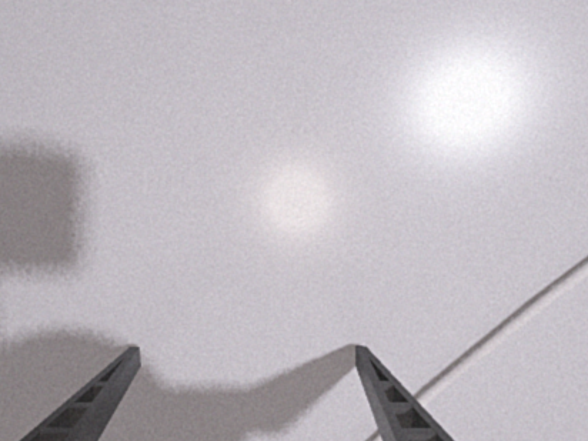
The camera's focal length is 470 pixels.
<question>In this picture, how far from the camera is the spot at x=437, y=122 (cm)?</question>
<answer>15.4</answer>
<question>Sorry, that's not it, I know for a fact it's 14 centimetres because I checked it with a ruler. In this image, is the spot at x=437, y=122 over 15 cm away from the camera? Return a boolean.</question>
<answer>false</answer>
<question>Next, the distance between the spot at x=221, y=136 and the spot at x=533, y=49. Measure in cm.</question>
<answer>8.8</answer>
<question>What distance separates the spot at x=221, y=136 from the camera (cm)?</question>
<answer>13.9</answer>
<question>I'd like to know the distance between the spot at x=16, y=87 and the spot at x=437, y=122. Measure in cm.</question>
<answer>12.1</answer>
